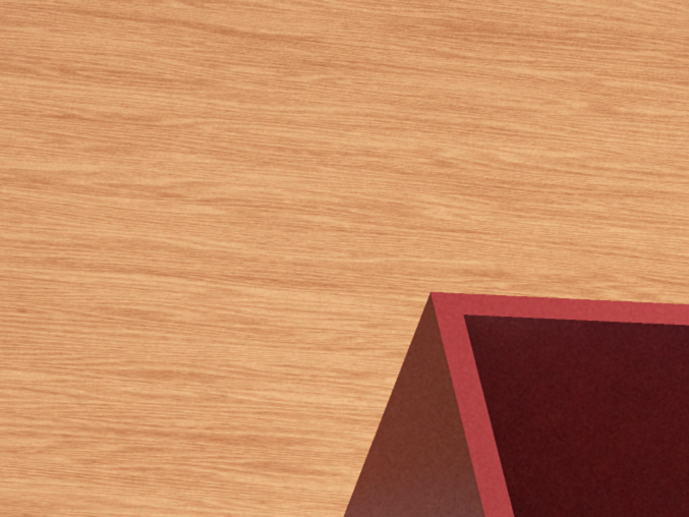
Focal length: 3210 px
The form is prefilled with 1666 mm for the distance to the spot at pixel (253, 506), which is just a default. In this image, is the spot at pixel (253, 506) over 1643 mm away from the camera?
Yes
